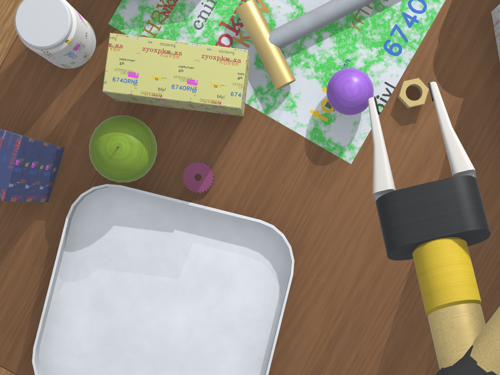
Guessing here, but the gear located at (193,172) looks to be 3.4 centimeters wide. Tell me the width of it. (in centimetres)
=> About 3.5 centimeters across.
